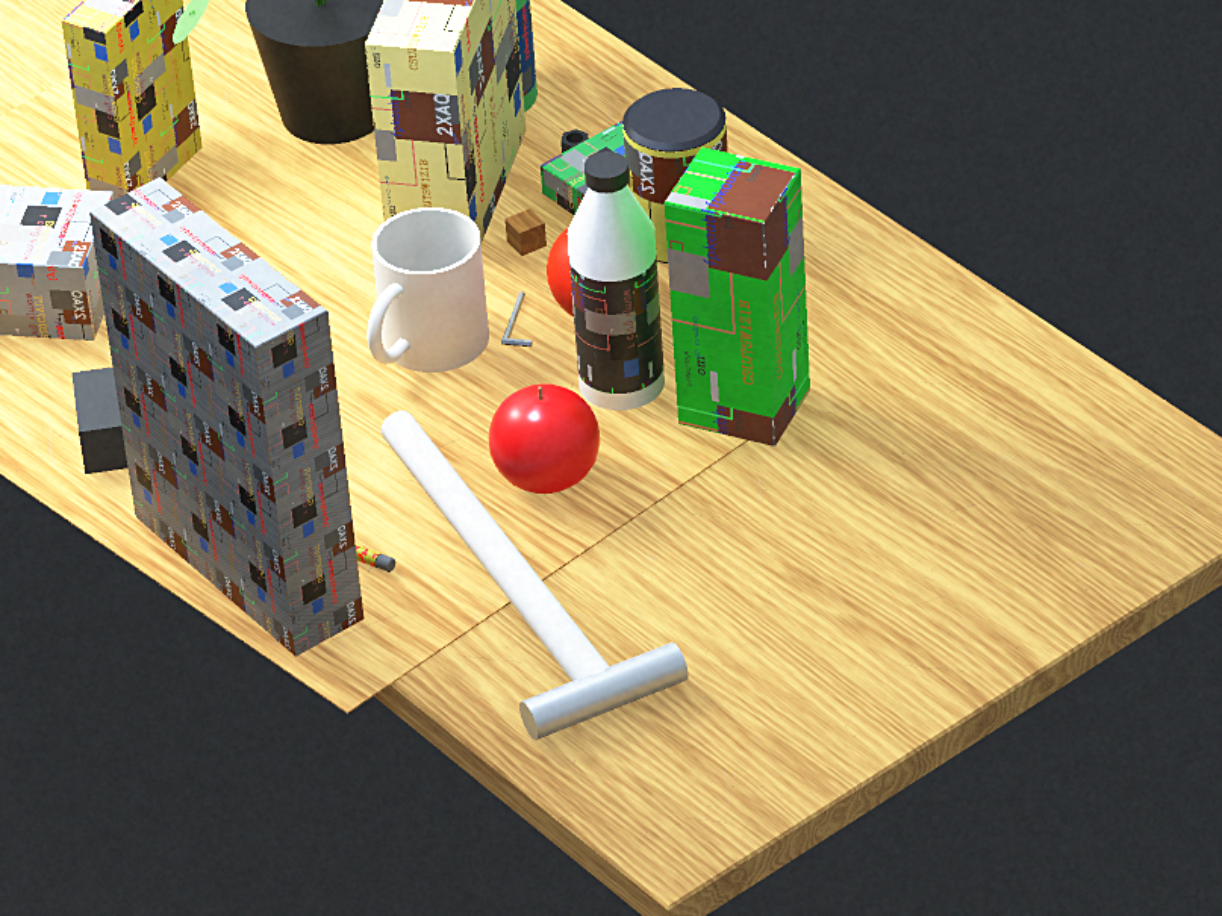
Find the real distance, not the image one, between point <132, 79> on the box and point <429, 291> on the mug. The distance is about 31 centimetres.
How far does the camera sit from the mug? About 362 centimetres.
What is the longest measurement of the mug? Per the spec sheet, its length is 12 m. About 12 centimetres, going by the photo. Is 12 m a typo?
